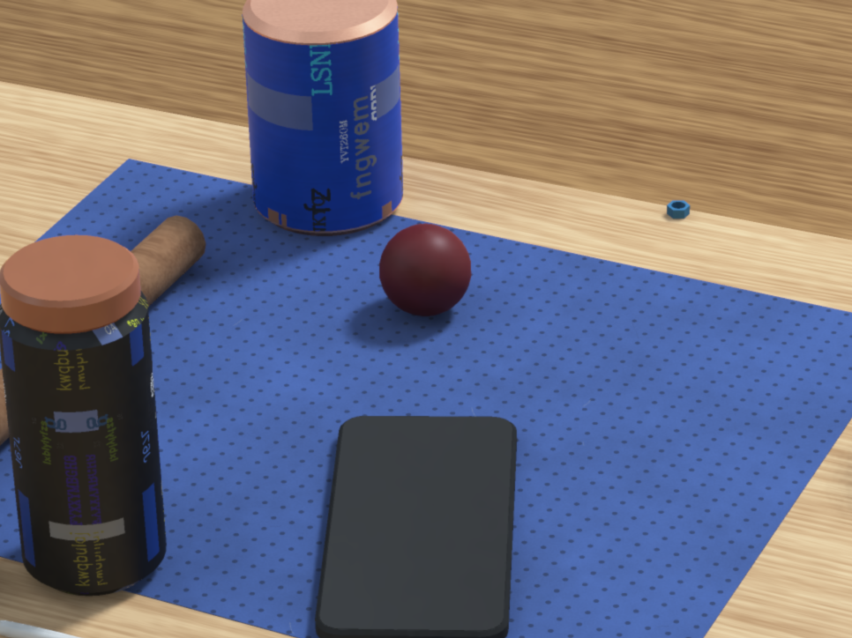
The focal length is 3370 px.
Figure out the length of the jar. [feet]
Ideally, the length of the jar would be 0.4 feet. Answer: Approximately 0.5 feet
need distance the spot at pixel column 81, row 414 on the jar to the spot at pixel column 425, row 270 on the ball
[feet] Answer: Approximately 0.8 feet
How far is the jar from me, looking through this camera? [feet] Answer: Approximately 4.4 feet
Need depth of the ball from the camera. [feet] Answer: Approximately 5 feet
